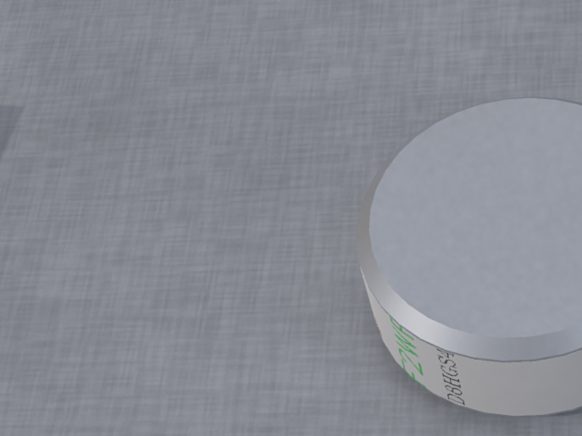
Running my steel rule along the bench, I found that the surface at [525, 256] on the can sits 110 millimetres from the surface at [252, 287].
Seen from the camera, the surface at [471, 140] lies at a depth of 554 millimetres.
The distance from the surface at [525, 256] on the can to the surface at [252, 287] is 110 millimetres.
